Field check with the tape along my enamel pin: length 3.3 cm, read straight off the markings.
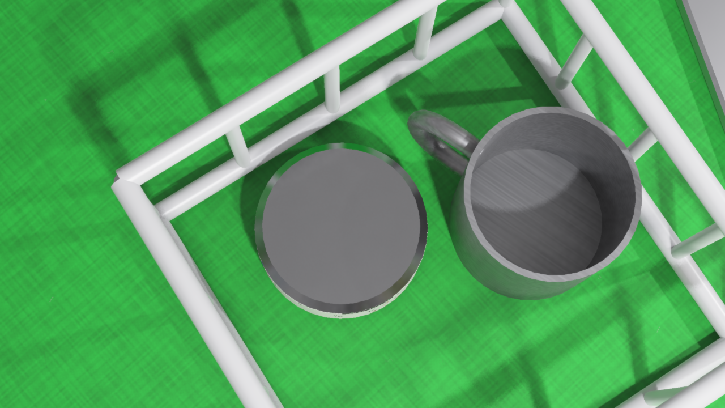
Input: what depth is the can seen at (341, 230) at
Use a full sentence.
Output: Along the camera's viewing axis, the can seen at (341, 230) is 57.8 cm out.
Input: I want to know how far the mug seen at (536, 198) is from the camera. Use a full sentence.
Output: The depth at the mug seen at (536, 198) is 61.4 cm.
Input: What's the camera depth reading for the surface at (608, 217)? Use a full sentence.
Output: The depth at the surface at (608, 217) is 59.8 cm.
